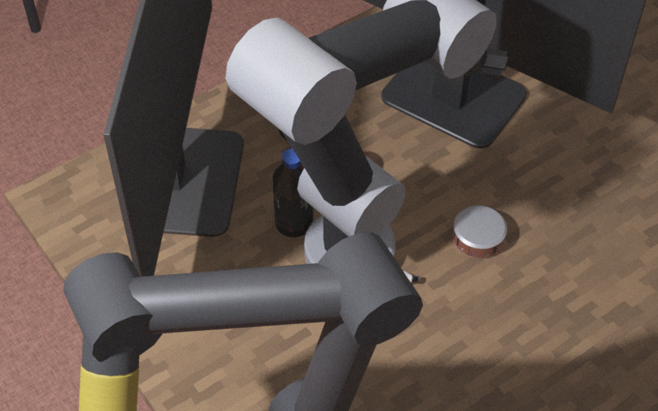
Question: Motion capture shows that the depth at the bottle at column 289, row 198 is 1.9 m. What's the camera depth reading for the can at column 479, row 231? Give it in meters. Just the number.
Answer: 1.95

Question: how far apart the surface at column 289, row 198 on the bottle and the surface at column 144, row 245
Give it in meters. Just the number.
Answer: 0.28

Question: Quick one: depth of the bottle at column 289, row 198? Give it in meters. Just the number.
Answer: 1.9

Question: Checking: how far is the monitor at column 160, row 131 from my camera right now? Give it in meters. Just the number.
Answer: 1.77

